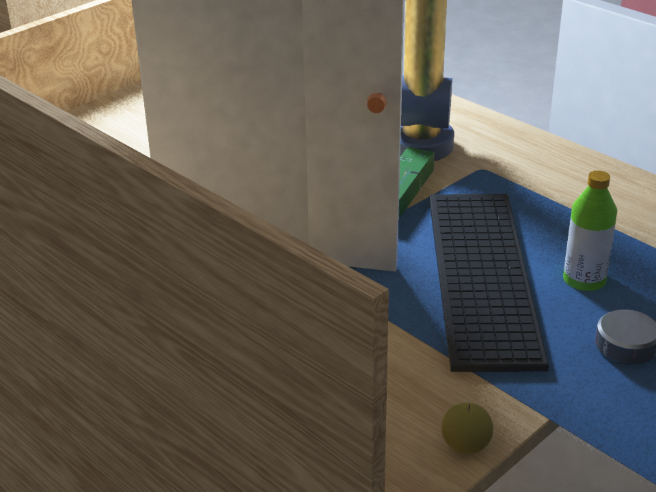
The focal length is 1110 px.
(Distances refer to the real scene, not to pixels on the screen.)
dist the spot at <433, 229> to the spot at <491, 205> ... 0.4 feet.
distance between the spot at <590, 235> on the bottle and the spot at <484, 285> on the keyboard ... 0.5 feet.
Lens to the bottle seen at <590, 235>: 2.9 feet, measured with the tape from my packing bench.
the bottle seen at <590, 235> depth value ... 2.9 feet.
